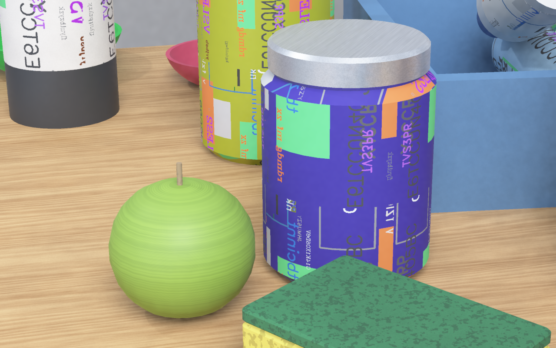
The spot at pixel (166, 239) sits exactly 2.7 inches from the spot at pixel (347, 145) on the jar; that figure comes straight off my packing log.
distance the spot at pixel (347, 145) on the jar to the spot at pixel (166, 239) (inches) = 2.7
